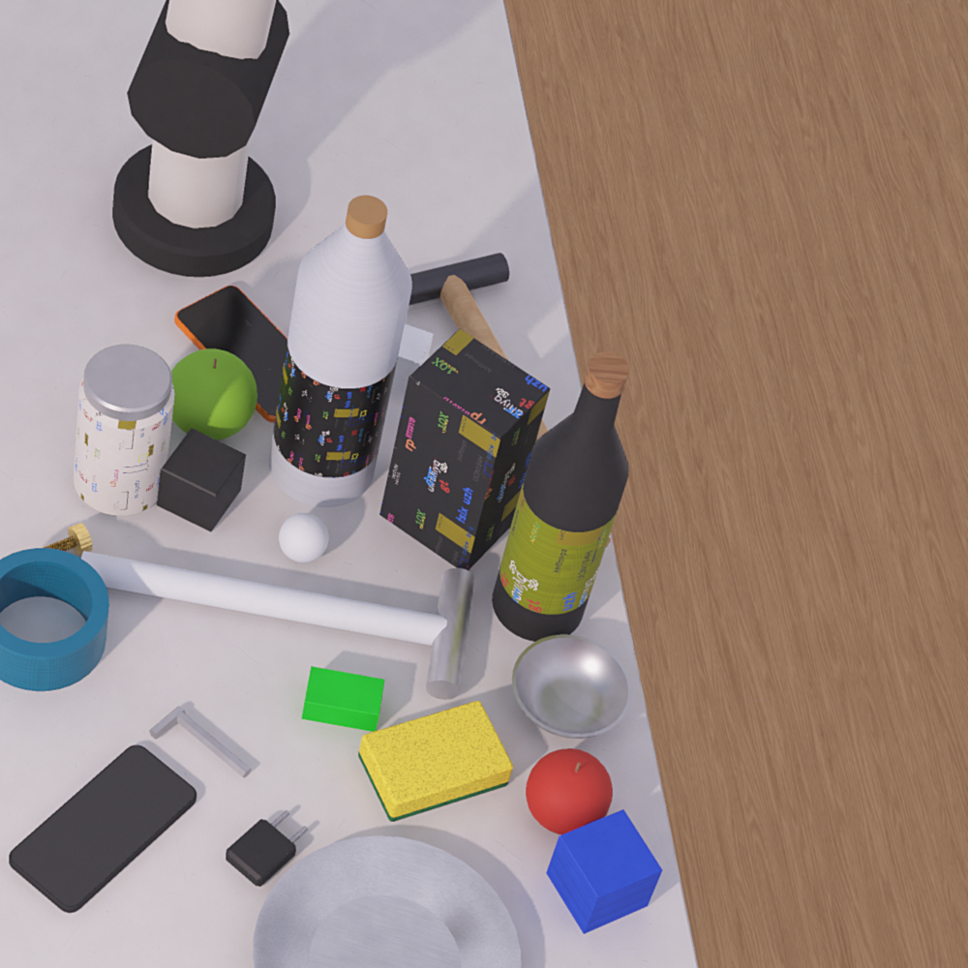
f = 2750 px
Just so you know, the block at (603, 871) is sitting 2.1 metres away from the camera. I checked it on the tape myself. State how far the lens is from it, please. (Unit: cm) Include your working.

Distance = 210.0 cm (as stated)
Answer: 210.0 cm
